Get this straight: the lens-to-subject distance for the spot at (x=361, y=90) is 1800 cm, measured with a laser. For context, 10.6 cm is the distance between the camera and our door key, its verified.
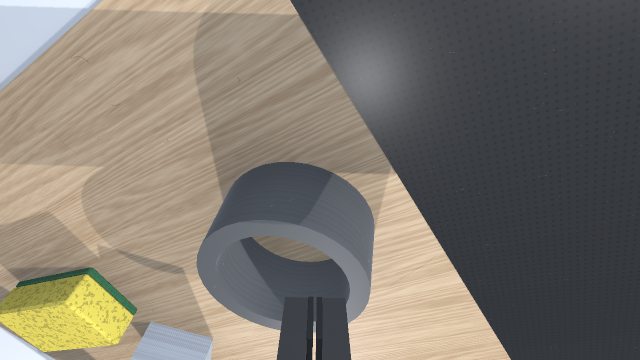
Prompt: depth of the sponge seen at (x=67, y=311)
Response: 30.9 cm

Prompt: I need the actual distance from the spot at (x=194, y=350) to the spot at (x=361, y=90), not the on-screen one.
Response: 92.6 cm

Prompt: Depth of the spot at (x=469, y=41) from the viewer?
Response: 102.7 cm

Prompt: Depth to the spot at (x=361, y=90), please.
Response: I think there's been a mix-up: it looks like 115.7 cm, not 1800 cm.

